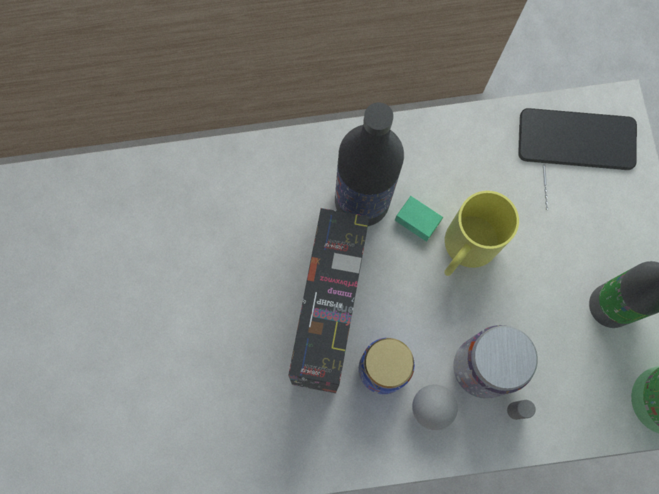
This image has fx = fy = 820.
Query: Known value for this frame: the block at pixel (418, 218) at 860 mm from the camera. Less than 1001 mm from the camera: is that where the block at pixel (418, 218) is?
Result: Yes.
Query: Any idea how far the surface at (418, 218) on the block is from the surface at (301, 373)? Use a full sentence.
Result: A straight line from the surface at (418, 218) on the block to the surface at (301, 373) would be 231 mm long.
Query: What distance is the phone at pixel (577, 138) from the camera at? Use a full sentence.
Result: The range from the camera to the phone at pixel (577, 138) is 897 mm.
